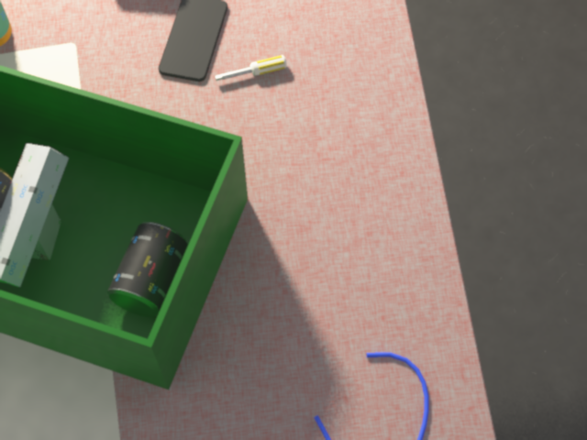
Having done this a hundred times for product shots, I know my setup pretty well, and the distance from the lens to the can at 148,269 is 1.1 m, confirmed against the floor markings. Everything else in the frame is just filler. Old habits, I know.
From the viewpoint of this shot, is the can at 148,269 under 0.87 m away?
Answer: no
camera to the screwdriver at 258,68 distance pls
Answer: ~1.28 m
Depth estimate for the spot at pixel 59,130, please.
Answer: ~1.21 m
